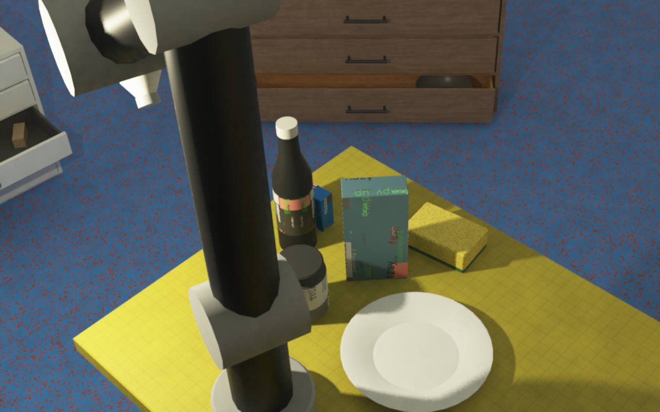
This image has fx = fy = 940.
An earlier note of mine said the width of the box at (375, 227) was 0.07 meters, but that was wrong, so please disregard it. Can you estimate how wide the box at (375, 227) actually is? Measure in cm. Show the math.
Depth ≈ 132.2 cm
Opposite edges: (343, 230), (407, 226)
Apparent span = √((407 − 343)² + (230 − 226)²) = 64 px
True span = depth × apparent span ÷ focal length = 132.2 × 64 ÷ 940 = 9.0 cm
